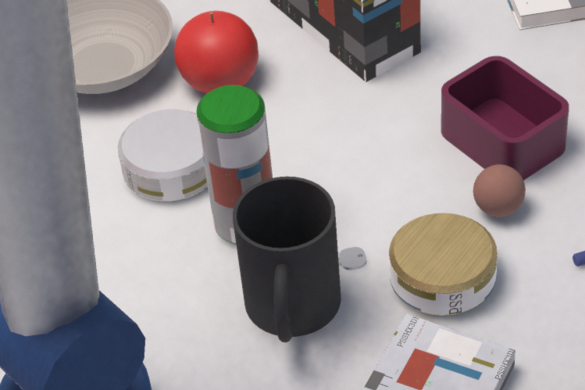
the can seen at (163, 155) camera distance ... 129 centimeters
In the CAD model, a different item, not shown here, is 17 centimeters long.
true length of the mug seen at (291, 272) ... 12 centimeters
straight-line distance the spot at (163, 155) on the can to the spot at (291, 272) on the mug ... 21 centimeters
